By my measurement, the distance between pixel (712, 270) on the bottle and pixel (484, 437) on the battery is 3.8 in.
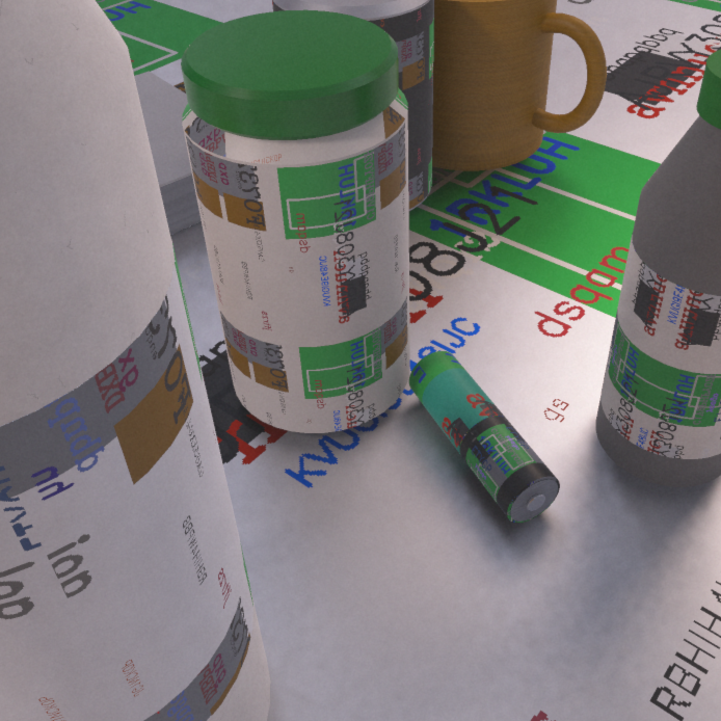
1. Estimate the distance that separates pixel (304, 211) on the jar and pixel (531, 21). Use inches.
approximately 9.1 in
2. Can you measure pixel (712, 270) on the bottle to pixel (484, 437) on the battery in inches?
3.8 in
